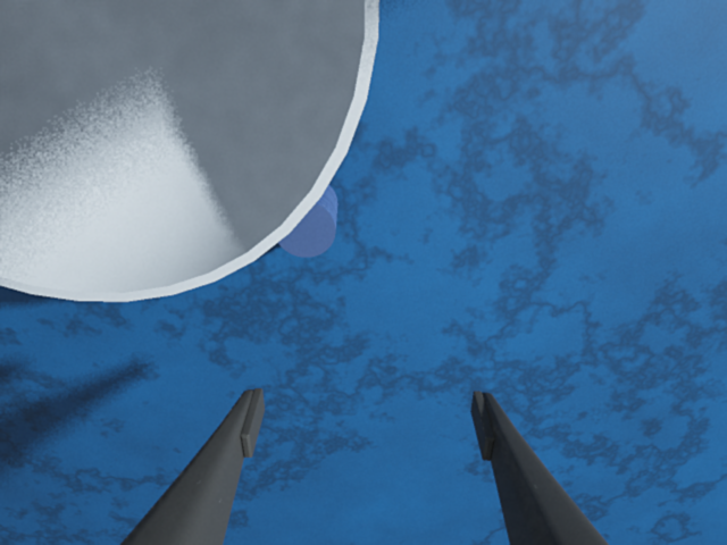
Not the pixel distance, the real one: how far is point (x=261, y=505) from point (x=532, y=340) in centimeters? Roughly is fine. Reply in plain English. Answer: Around 18 cm, point to point.
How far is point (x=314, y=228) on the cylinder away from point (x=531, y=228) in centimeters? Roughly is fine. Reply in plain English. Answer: It comes to 9 cm.
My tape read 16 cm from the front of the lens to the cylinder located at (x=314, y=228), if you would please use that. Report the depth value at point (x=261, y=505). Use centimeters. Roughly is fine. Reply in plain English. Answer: The depth is 27 cm.
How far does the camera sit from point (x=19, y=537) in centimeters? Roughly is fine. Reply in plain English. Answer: The camera is 28 cm from point (x=19, y=537).
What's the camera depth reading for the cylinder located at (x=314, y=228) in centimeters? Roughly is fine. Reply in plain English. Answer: The depth is 16 cm.
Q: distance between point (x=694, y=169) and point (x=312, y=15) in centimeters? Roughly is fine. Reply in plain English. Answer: I get 14 cm.
